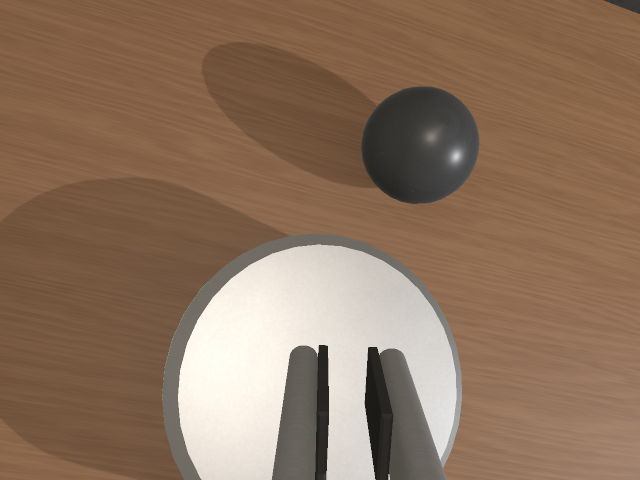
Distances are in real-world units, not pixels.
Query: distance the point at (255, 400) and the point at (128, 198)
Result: 81 millimeters
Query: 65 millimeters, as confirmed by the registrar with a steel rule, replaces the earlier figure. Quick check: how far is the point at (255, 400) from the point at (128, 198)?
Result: 65 millimeters
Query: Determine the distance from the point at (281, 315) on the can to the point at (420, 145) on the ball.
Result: 54 millimeters
